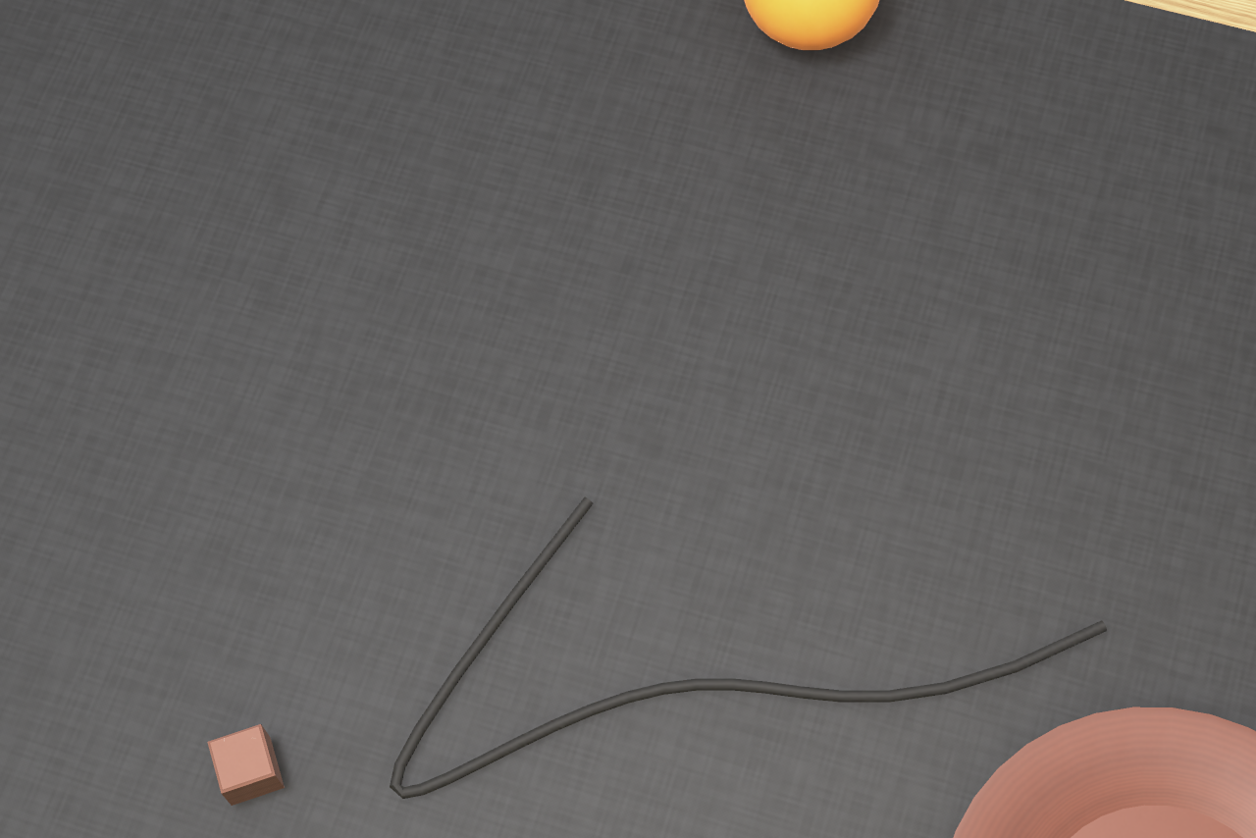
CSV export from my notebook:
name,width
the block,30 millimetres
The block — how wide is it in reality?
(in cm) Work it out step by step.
Actual span = 3.0 cm (your figure)
So the width is 3.0 cm.
